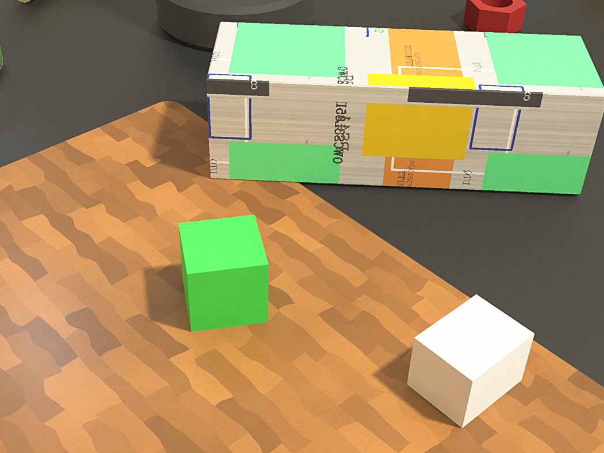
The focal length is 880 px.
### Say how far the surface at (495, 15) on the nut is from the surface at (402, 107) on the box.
Roughly 218 mm

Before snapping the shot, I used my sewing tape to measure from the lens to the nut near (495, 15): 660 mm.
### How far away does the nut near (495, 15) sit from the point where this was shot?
660 mm

